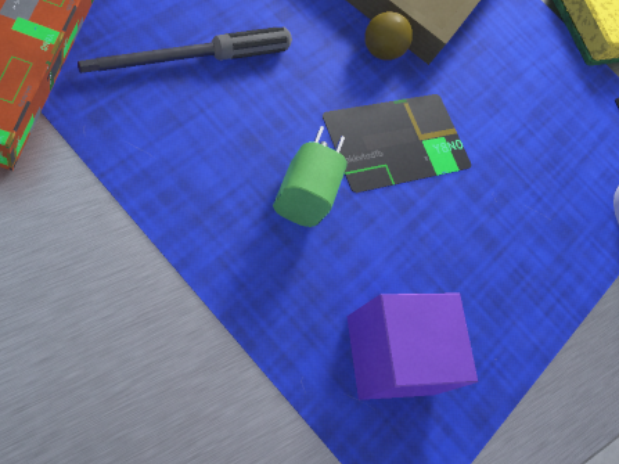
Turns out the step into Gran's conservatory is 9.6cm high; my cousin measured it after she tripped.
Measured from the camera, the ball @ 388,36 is 40.5cm away.
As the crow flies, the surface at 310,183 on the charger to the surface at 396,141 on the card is 9.5cm.
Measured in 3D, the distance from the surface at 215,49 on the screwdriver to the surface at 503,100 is 19.7cm.
